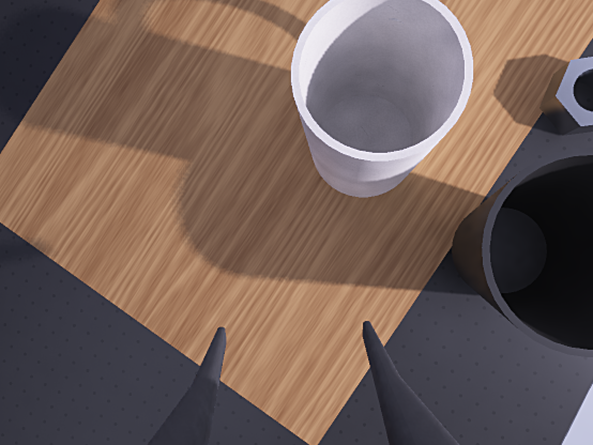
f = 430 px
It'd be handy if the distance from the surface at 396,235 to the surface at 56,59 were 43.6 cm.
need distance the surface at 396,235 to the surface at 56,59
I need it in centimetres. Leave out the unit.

25.7

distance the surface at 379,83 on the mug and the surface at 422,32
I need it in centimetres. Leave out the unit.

7.1

